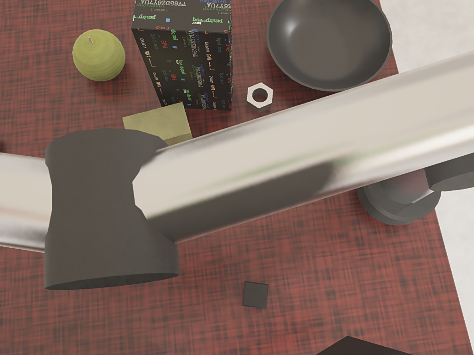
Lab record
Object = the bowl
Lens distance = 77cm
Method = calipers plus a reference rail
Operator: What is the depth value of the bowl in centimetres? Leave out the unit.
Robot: 77
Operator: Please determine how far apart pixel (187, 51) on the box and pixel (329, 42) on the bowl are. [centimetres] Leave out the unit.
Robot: 31.8
